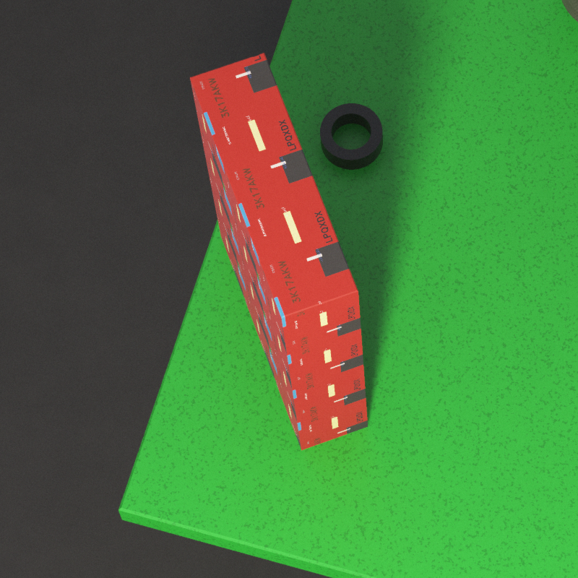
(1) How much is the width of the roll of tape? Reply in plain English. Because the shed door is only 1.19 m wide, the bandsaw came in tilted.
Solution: 0.05 m, roughly.
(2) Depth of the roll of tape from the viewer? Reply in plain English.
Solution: Its depth is about 2.08 m.
